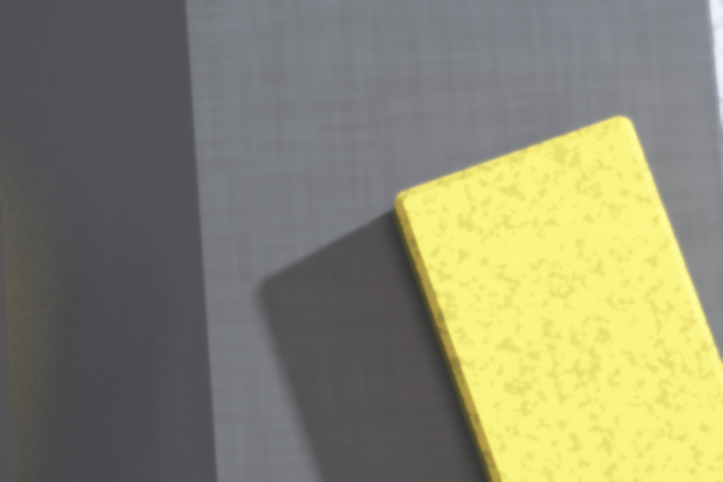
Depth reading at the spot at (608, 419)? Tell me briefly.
Maybe 26.8 centimeters.
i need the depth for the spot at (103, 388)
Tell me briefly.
Close to 17.5 centimeters.
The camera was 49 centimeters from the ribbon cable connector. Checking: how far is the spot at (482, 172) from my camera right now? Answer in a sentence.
I'd estimate 27.2 centimeters.
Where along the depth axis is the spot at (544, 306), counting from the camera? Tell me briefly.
About 27 centimeters from the camera.
